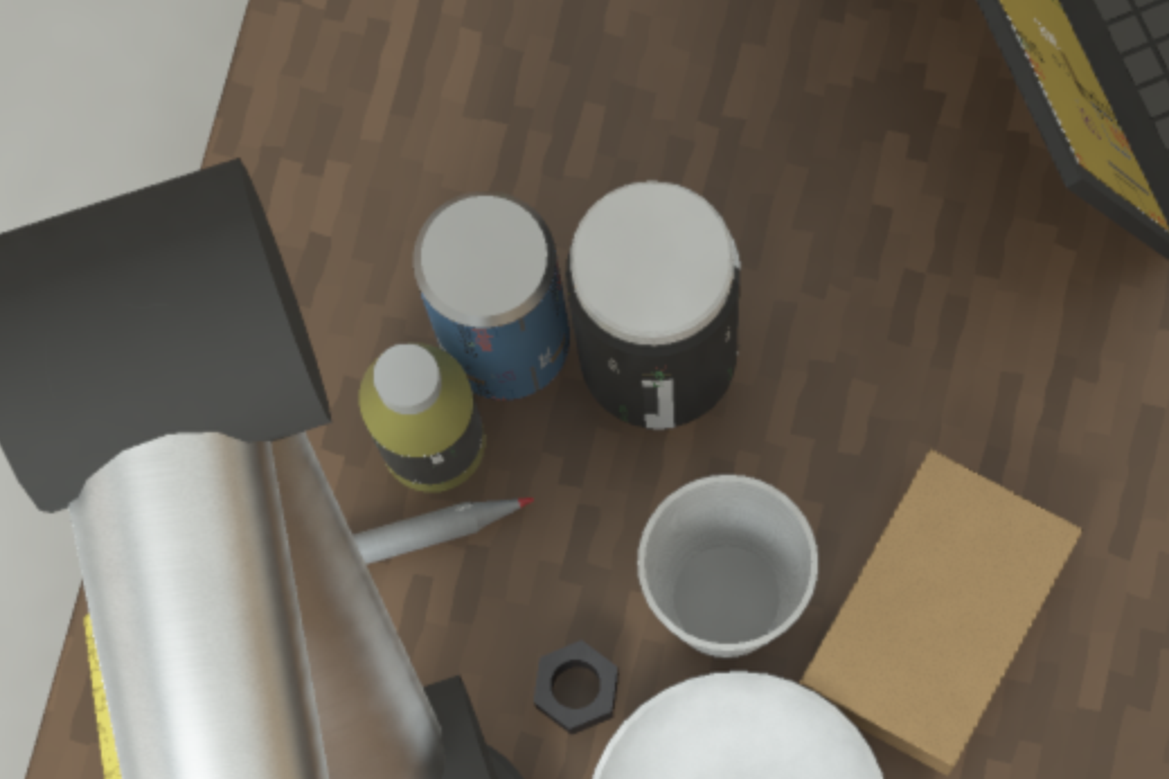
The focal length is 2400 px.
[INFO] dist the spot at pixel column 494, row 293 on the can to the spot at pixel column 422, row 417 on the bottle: 0.068 metres
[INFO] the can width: 0.063 metres
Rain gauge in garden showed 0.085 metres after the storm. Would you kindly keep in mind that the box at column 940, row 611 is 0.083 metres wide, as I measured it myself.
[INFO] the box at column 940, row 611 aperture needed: 0.083 metres
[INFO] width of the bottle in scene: 0.051 metres
